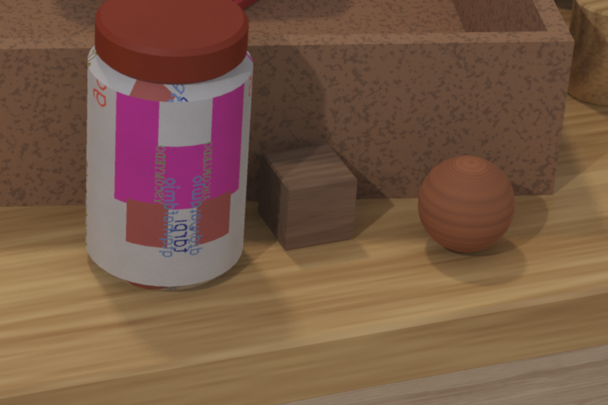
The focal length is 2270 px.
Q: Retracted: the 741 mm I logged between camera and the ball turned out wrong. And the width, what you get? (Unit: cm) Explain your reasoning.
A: Distance ≈ 92.6 cm
Edges: (417, 204), (514, 204)
Apparent span = 514 - 417 = 97 px
Actual span = distance · apparent span / focal length = 92.6 · 97 / 2270 = 4.0 cm
